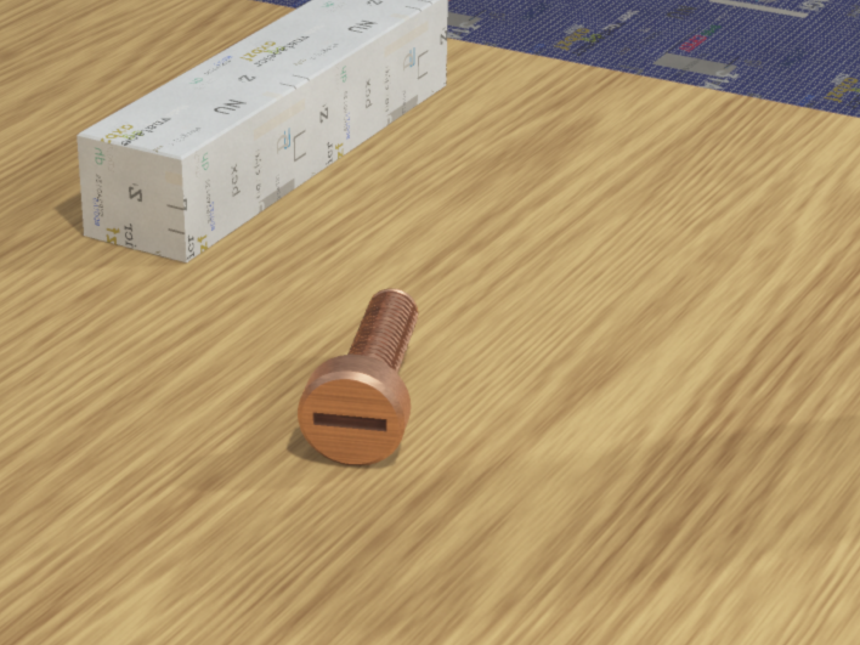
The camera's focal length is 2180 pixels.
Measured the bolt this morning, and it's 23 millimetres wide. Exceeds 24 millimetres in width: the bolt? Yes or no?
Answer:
No.
